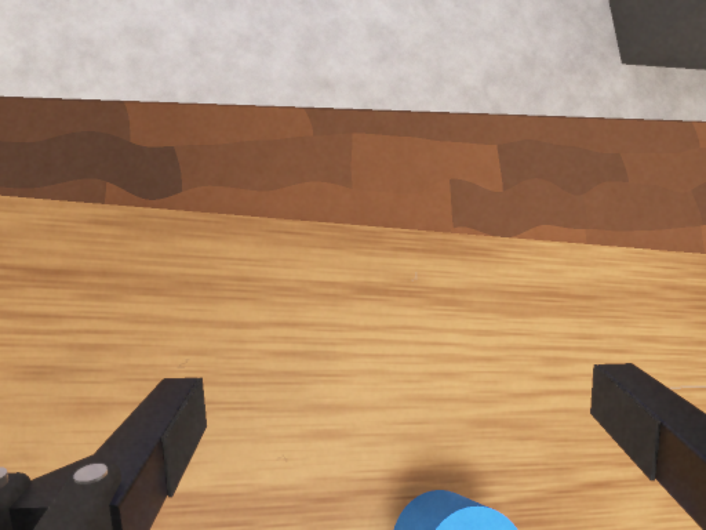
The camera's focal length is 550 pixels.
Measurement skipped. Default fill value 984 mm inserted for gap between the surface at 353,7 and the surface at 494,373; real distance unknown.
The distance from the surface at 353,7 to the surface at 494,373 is 1289 mm.
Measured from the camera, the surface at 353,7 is 1340 mm away.
